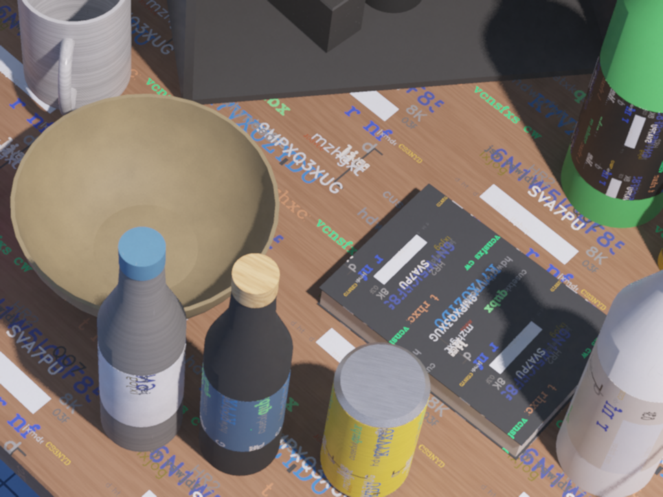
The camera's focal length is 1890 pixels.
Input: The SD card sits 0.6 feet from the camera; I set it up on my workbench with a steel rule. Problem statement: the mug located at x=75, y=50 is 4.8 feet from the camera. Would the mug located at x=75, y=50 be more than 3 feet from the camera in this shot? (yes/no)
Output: yes
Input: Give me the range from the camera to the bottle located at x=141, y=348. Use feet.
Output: 4.1 feet
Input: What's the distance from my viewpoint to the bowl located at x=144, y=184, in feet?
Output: 4.9 feet
